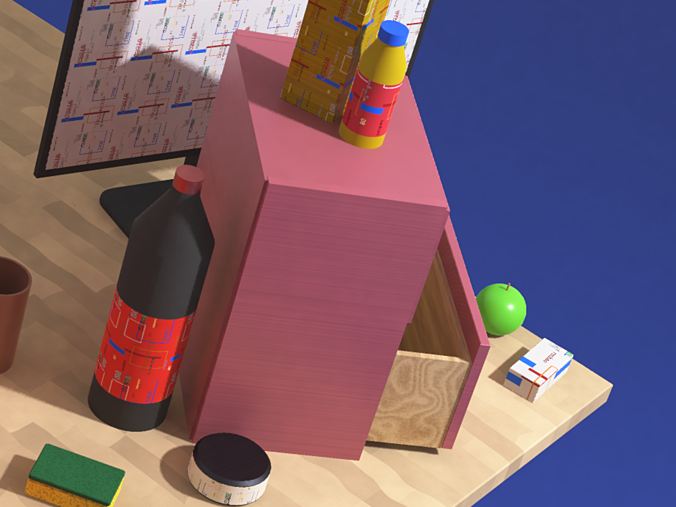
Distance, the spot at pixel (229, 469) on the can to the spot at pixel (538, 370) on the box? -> 1.6 ft
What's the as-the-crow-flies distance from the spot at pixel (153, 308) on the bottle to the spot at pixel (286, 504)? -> 0.8 ft
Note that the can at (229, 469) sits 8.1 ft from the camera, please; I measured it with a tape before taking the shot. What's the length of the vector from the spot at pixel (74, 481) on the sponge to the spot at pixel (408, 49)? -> 2.6 ft
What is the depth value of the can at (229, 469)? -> 8.1 ft
